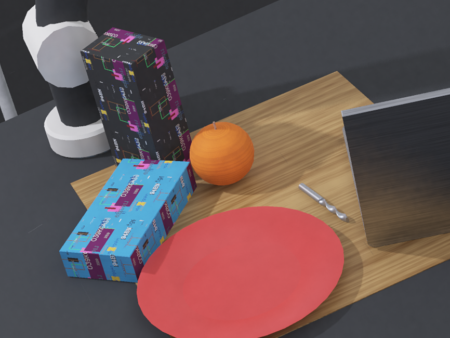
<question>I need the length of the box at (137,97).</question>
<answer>0.16m</answer>
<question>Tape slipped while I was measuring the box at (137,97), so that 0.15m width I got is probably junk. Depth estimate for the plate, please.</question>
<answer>1.59m</answer>
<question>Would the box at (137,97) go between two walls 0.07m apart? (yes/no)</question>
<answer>No</answer>
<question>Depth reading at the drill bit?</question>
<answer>1.66m</answer>
